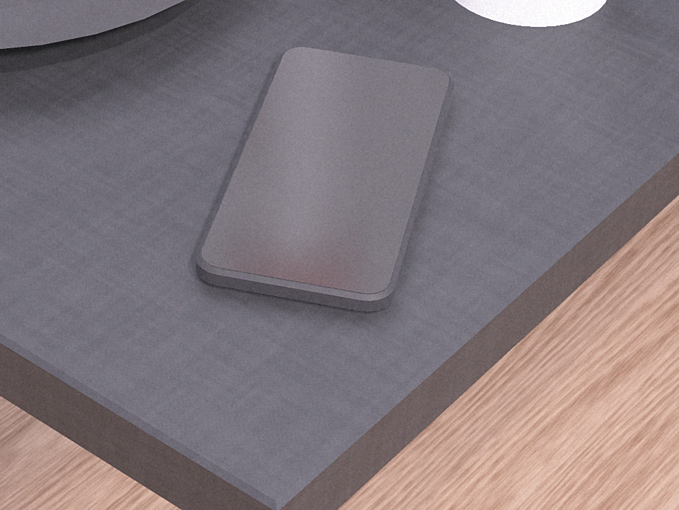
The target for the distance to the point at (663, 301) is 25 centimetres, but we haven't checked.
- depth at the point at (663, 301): 176 centimetres
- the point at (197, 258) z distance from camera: 71 centimetres
